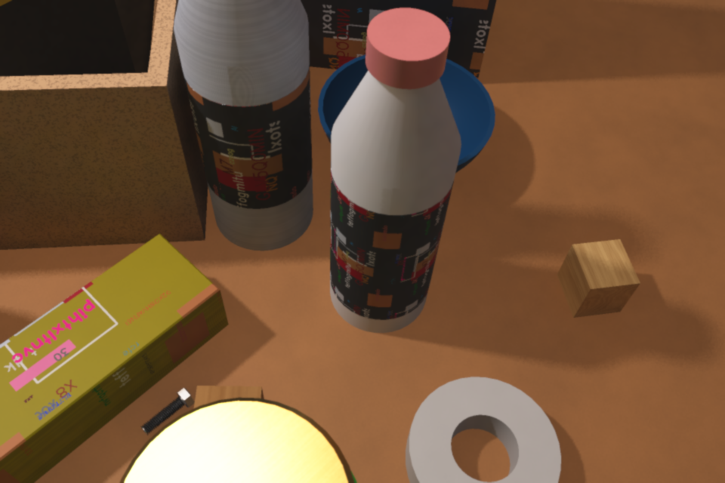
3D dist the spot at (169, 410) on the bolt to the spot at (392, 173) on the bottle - 167 millimeters
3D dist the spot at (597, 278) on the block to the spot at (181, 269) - 218 millimeters
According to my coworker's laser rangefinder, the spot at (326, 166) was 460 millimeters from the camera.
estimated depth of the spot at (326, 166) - 460 millimeters
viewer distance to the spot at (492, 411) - 343 millimeters
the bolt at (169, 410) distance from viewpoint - 349 millimeters
